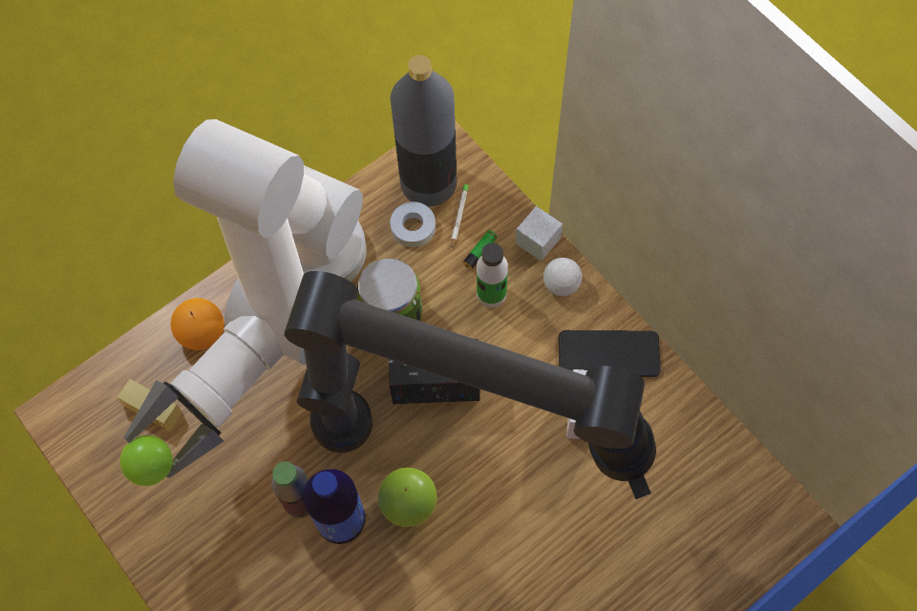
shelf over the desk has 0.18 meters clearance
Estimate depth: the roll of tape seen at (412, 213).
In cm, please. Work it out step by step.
Physical size ≈ 6.6 cm
Edge pixels: (391, 224), (435, 224)
Size in pixels = 435 - 391 = 44 px
Focal length ≈ 1200 px
Depth = focal length × physical size / size in pixels = 1200 × 6.6 / 44 = 180.0 cm
